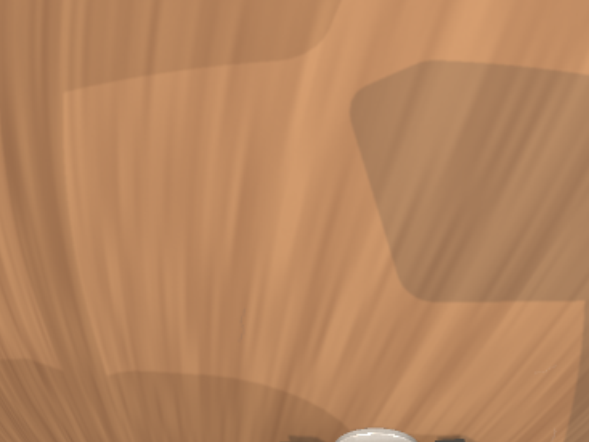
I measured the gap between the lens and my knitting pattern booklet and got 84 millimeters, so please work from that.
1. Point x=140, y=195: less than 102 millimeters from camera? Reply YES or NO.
YES
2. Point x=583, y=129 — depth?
57 millimeters
